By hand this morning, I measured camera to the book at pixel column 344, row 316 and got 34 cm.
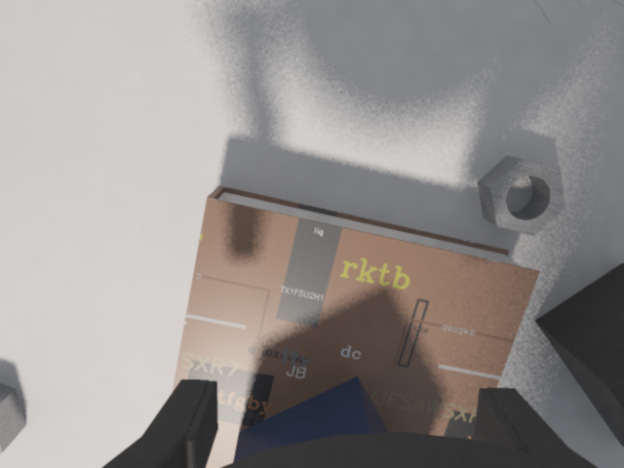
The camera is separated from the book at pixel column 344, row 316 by 34 cm.
